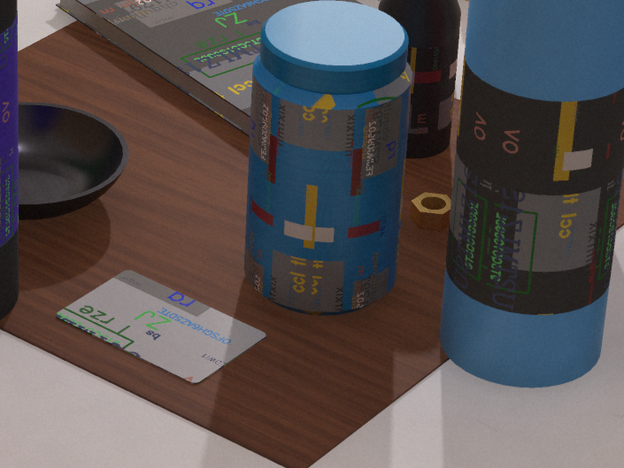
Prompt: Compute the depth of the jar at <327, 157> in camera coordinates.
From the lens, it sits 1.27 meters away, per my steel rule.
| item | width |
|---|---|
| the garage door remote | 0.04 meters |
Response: According to the information above, 1.27 meters.

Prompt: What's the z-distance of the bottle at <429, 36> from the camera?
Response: The depth is 1.42 meters.

